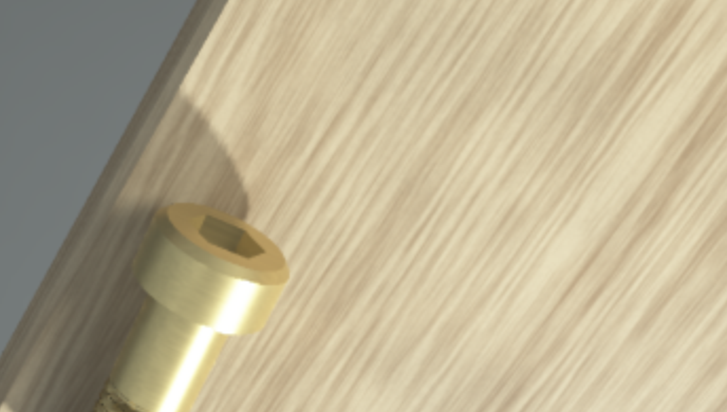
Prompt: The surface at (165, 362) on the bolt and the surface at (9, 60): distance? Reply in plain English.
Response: Approximately 92.2 centimetres.

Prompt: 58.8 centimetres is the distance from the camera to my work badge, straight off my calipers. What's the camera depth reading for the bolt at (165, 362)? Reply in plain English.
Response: The camera is 19.3 centimetres from the bolt at (165, 362).

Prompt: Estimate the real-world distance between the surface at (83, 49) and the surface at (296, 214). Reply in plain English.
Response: Just about 89.7 centimetres.

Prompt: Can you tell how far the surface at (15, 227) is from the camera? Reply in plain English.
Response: 111.1 centimetres from the camera.

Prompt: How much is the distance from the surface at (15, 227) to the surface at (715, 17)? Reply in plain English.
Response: They're about 98.8 centimetres apart.

